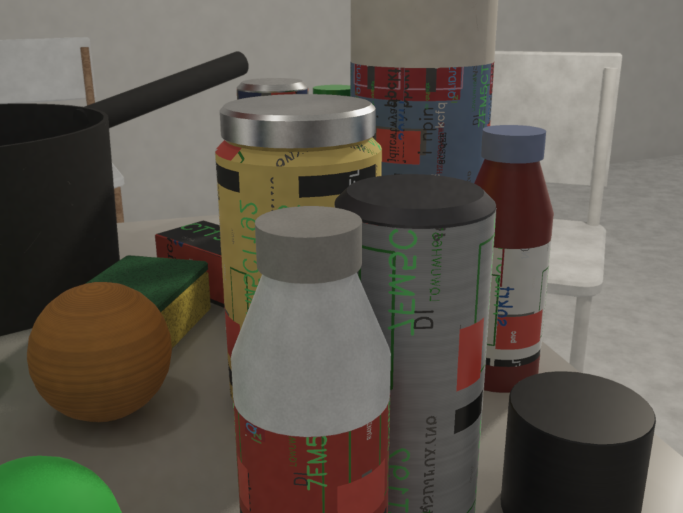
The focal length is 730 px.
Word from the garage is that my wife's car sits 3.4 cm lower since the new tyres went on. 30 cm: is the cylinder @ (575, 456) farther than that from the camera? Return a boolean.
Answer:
False
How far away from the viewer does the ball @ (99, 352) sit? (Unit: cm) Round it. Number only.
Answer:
32
